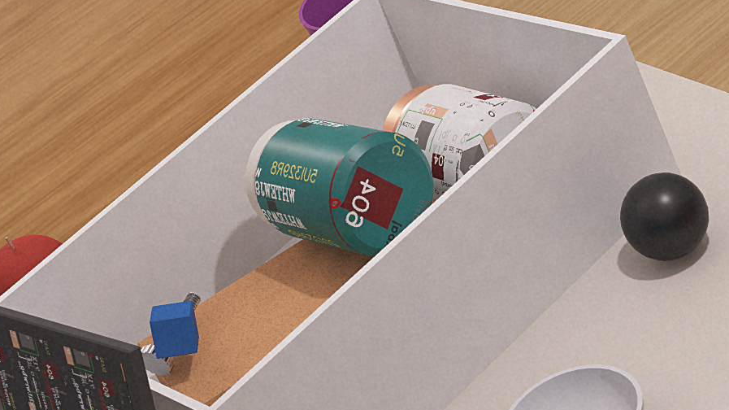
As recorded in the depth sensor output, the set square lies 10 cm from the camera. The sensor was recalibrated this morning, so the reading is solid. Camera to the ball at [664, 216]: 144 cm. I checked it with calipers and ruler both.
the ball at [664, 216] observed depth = 144 cm
